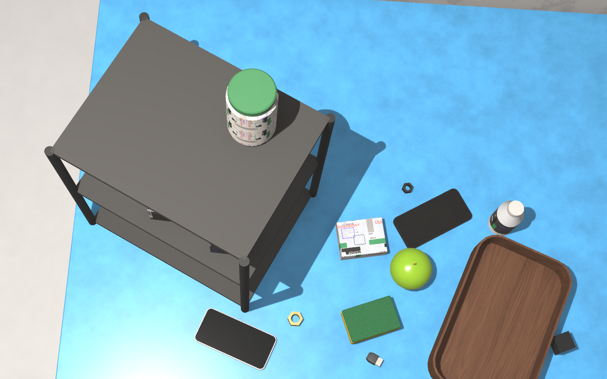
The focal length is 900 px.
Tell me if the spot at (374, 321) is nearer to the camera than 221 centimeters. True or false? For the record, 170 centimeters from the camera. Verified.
true
